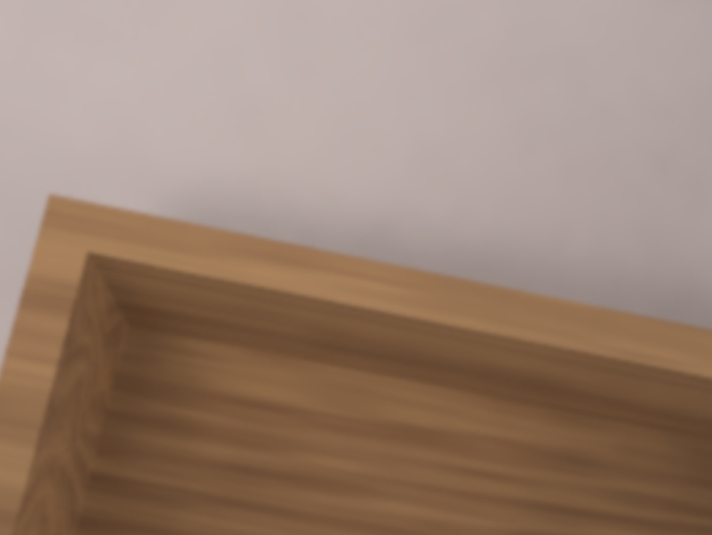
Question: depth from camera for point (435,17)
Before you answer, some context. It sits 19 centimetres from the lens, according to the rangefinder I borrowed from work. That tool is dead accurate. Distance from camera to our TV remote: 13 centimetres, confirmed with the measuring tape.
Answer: 19 centimetres.

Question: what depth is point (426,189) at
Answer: Around 18.3 centimetres.

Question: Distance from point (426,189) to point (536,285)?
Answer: Around 2 centimetres.

